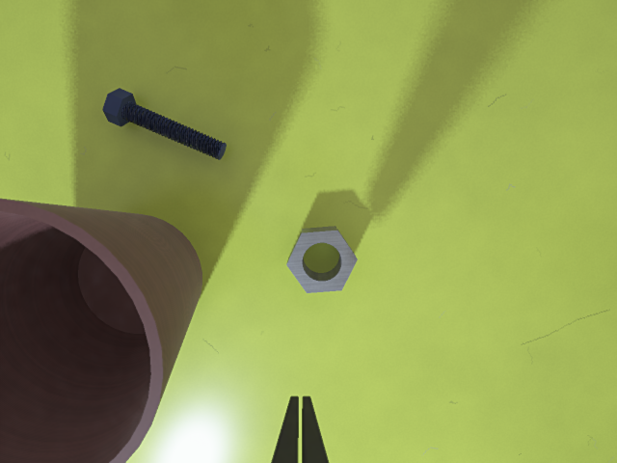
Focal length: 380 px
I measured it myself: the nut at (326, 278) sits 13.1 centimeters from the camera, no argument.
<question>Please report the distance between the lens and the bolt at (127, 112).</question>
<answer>roughly 12.3 centimeters</answer>
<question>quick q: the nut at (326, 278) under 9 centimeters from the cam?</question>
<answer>no</answer>
